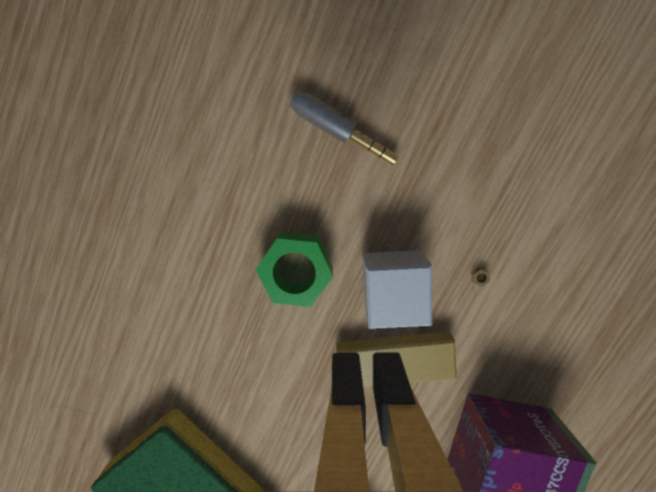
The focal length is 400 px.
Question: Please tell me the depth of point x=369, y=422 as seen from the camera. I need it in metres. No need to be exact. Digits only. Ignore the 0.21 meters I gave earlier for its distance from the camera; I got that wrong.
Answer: 0.27

